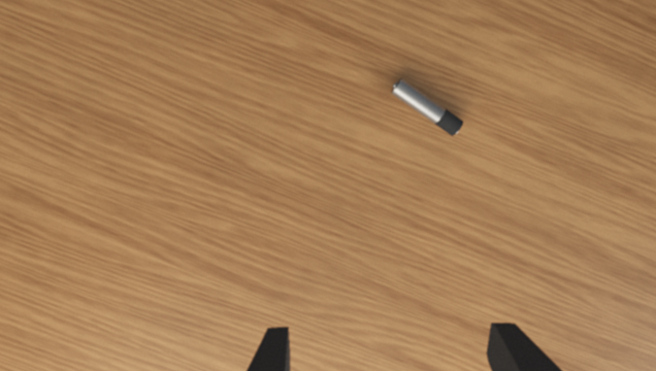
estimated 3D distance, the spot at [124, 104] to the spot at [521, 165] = 23.9 centimeters
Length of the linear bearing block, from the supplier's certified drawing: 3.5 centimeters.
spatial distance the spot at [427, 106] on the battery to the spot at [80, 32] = 20.3 centimeters
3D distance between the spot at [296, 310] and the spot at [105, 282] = 12.3 centimeters
